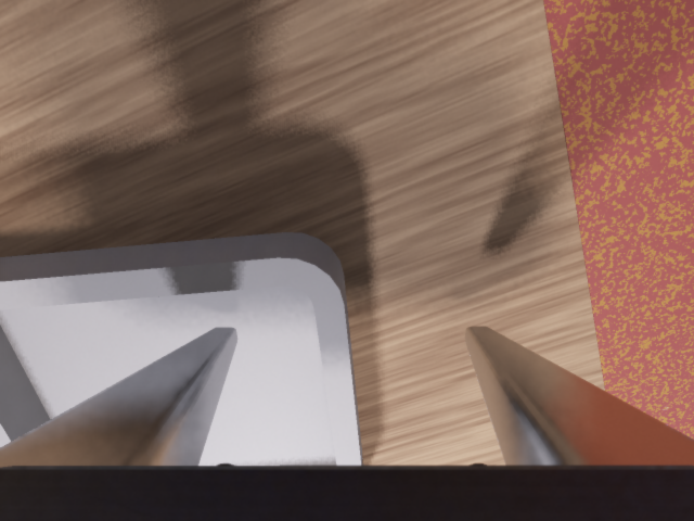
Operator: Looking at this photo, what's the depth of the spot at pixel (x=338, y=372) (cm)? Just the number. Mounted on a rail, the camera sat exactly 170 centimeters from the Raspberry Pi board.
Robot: 11.4
